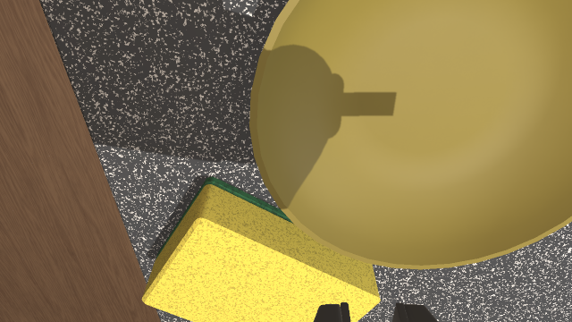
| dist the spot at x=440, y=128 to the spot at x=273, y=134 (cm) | 8.7 |
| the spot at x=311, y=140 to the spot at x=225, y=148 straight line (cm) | 4.7 |
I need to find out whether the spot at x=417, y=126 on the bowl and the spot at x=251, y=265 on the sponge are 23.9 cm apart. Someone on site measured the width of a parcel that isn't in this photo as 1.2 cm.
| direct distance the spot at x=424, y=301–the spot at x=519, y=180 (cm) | 11.8 |
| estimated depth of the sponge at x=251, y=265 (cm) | 21.5 |
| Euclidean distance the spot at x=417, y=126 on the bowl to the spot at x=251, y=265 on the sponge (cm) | 11 |
